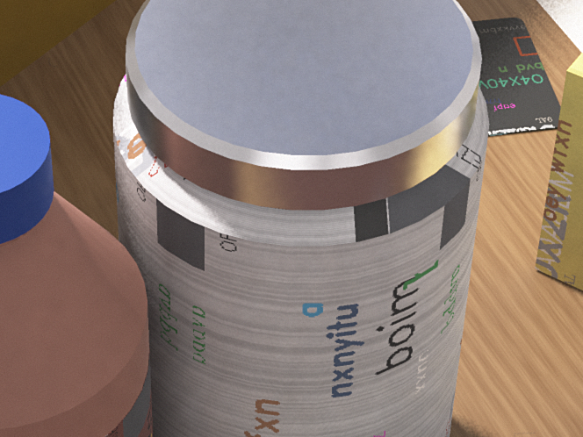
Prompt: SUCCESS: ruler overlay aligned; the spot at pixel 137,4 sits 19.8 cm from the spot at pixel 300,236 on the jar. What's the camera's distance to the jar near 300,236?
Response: 29.9 cm.

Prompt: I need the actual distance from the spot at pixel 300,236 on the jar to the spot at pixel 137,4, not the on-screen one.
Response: That's given as 19.8 cm.

